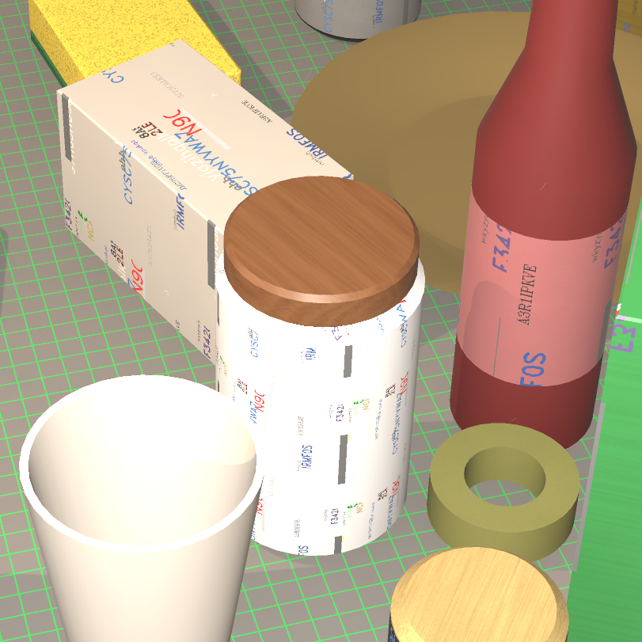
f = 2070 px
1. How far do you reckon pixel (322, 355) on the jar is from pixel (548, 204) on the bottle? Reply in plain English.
My estimate is 10.4 cm.
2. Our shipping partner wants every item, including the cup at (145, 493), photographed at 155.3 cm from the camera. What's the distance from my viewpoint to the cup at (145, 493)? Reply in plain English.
It's roughly 76 cm from the lens.
